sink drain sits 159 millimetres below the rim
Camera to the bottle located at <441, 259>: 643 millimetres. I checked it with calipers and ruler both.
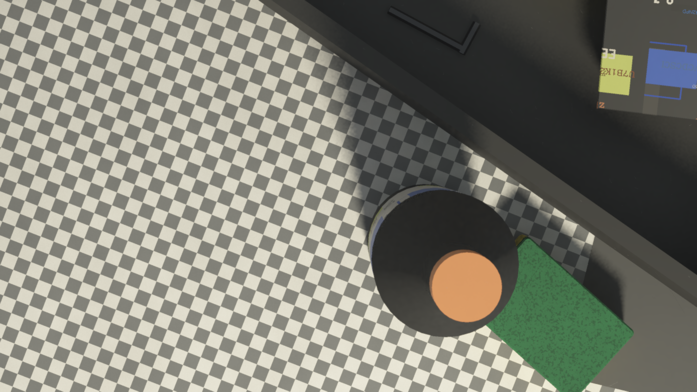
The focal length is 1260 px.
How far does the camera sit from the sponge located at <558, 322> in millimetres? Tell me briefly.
The camera is 951 millimetres from the sponge located at <558, 322>.
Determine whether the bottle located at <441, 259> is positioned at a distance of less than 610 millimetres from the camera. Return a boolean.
False
